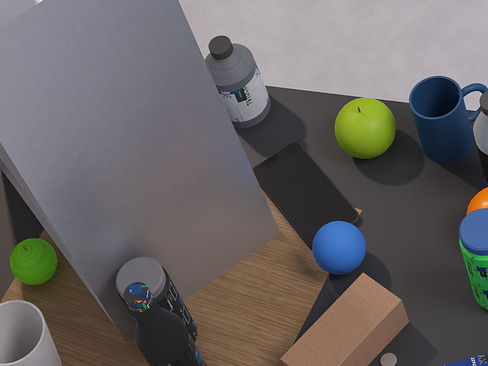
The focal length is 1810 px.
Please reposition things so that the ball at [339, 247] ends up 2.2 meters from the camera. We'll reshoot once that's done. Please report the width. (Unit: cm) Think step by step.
Depth ≈ 222.4 cm
Opposite edges: (312, 247), (365, 247)
Apparent size = 365 − 312 = 53 px
Real size = depth × apparent size ÷ focal length = 222.4 × 53 ÷ 1810 = 6.5 cm
